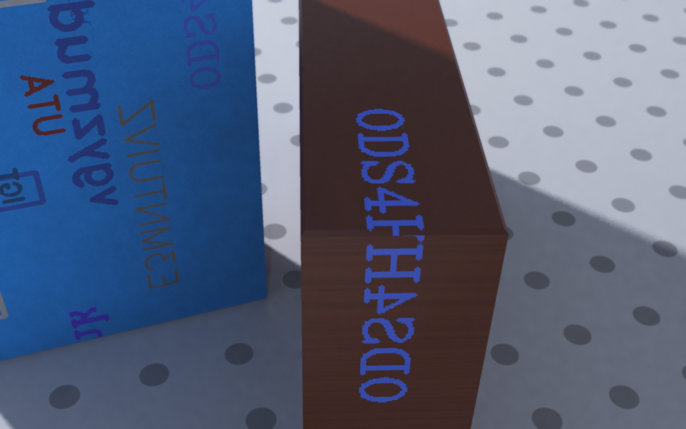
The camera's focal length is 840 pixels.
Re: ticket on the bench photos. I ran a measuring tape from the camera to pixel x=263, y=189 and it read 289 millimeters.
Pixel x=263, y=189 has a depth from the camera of 289 millimeters.
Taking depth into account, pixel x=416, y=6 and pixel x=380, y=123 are 51 millimeters apart.
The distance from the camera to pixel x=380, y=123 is 159 millimeters.
